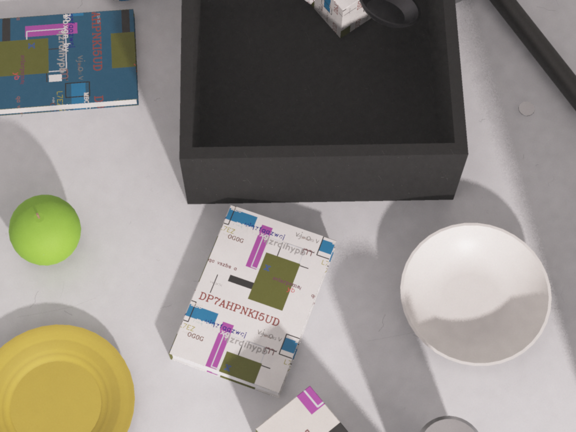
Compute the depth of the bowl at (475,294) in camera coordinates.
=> 1.32 meters.
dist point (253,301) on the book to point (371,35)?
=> 0.37 meters.
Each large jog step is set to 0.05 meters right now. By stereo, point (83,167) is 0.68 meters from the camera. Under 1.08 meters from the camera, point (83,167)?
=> Yes.
